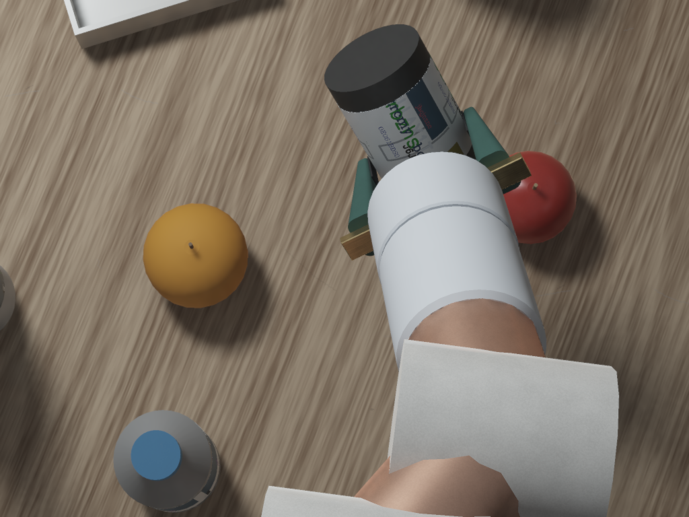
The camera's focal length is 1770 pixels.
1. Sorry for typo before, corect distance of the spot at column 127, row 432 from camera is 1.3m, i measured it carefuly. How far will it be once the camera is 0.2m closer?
1.1m
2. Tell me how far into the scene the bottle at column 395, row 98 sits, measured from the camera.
approx. 1.15m
